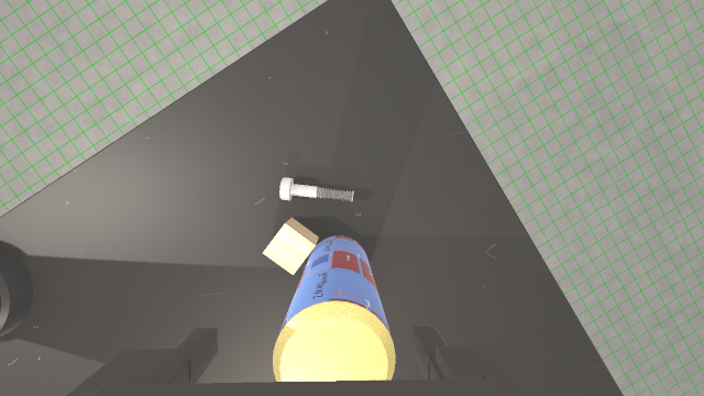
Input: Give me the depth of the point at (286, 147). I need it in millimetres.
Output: 237 mm
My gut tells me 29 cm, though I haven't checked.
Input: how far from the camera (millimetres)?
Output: 237 mm
